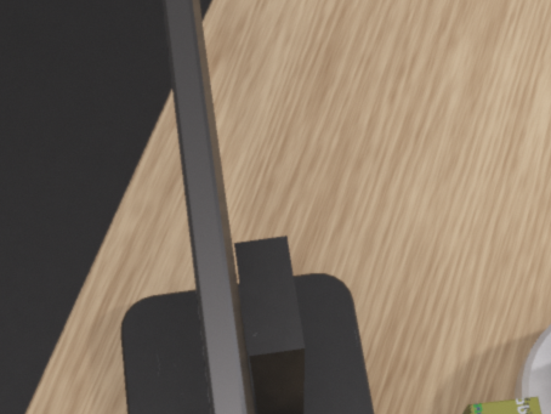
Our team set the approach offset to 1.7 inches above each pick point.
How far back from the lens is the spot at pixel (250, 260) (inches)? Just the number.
19.1

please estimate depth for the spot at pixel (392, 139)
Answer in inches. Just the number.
32.6

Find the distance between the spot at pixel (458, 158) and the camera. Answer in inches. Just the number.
32.3

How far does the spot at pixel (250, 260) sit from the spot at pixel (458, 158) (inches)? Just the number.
14.6

